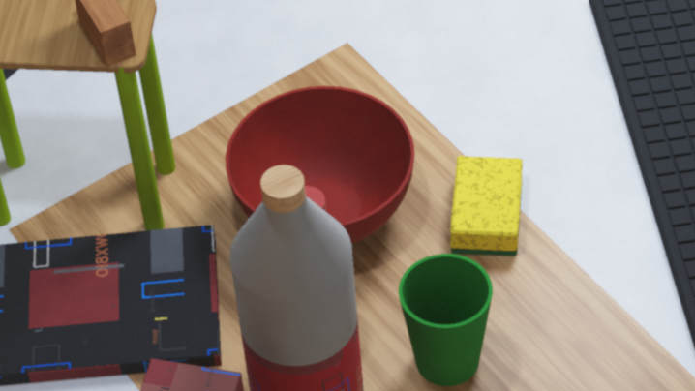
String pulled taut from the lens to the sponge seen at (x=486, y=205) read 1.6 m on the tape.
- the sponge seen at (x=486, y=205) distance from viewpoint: 1.6 m.
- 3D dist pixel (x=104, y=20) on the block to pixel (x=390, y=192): 0.27 m.
